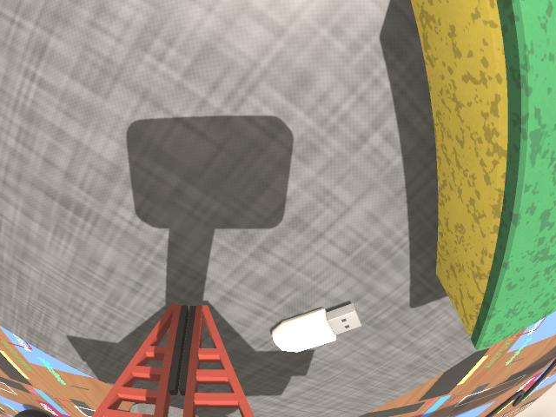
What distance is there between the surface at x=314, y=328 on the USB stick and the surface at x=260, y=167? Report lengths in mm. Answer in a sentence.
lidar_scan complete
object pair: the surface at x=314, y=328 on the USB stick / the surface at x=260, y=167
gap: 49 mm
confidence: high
A straight line from the surface at x=314, y=328 on the USB stick to the surface at x=260, y=167 would be 49 mm long.
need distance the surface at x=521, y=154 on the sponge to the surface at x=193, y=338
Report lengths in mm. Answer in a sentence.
A string stretched from the surface at x=521, y=154 on the sponge to the surface at x=193, y=338 would measure 76 mm.
